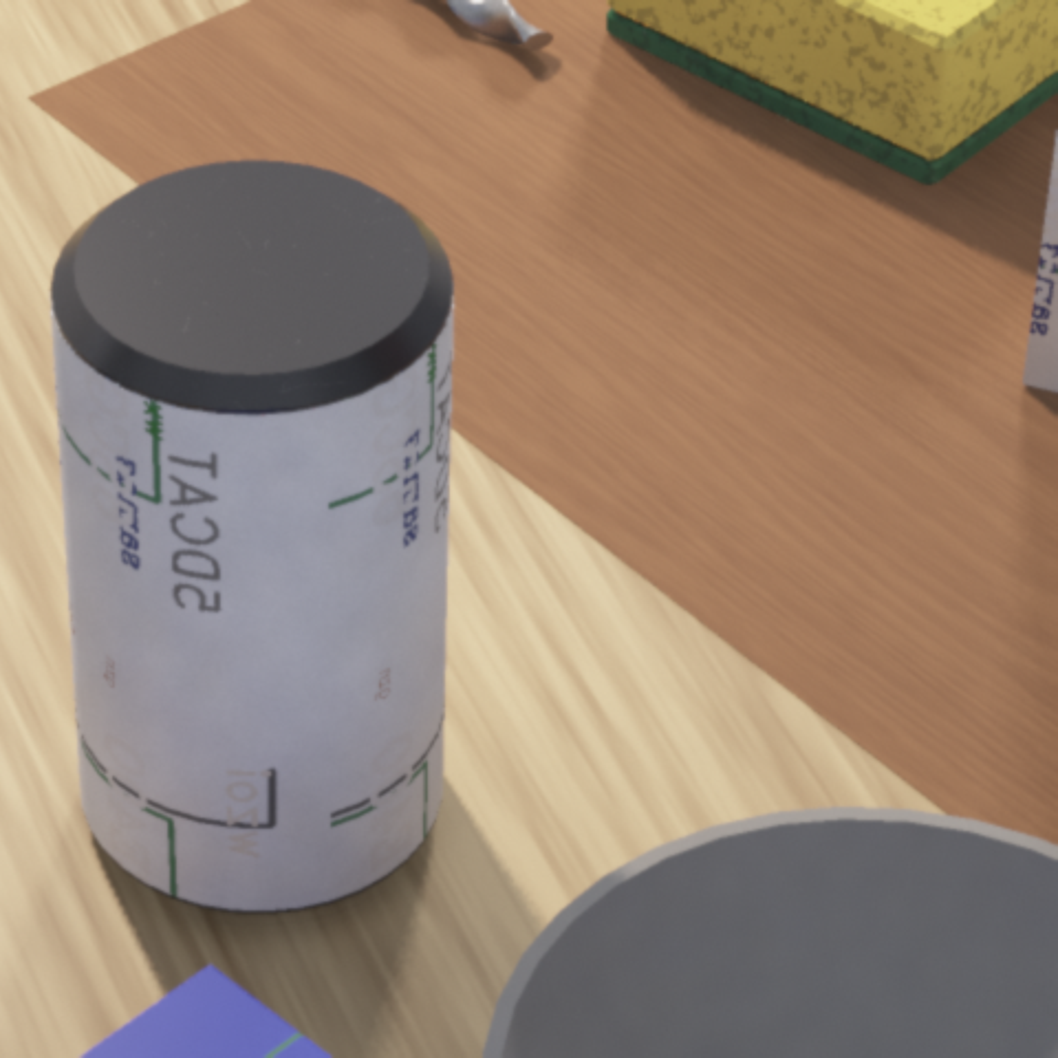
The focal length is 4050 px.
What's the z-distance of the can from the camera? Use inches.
25.7
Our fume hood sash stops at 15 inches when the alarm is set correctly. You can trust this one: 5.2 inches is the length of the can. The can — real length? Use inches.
5.2
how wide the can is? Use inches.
2.5
